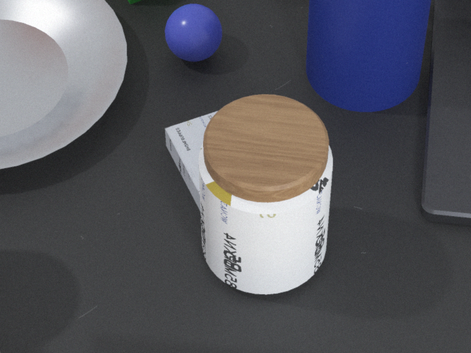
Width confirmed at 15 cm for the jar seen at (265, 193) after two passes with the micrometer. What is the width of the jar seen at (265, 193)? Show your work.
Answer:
True size ≈ 15.0 cm, as given
So the width is 15.0 cm.
